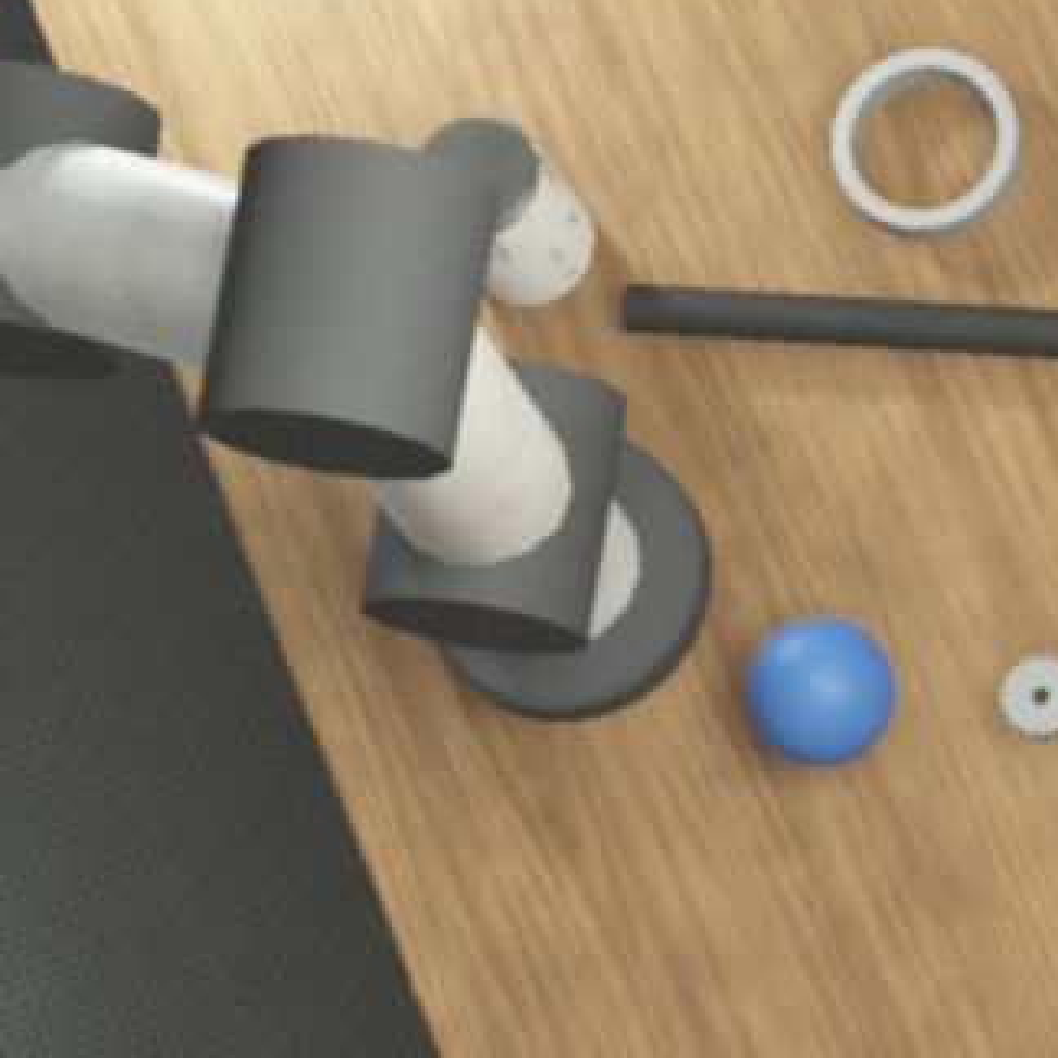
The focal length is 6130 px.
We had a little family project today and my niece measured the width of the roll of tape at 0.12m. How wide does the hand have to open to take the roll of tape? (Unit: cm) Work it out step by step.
True span: about 12.0 cm (from the question)
No estimate is needed, so the answer is 12.0 cm.
